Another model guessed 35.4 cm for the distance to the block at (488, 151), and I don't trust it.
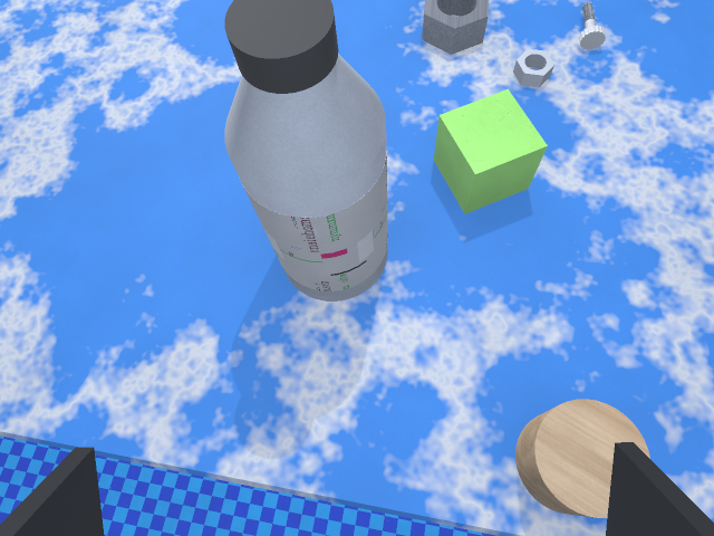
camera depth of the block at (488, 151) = 25.2 cm.
